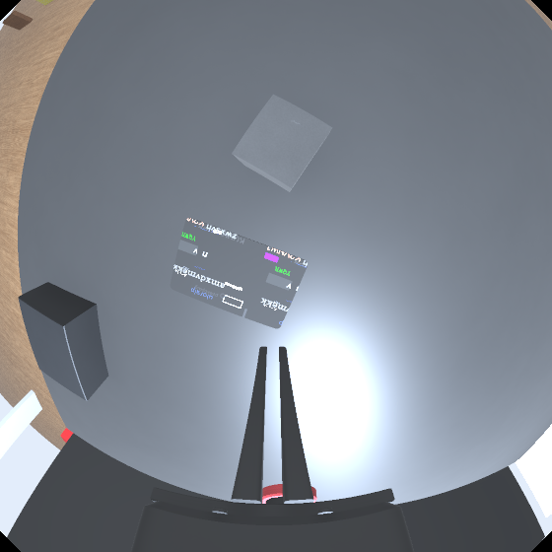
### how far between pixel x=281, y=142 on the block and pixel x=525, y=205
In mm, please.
~240 millimeters

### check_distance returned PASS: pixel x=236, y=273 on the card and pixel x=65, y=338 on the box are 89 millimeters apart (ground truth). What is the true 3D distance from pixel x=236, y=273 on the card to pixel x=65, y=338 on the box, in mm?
89 millimeters

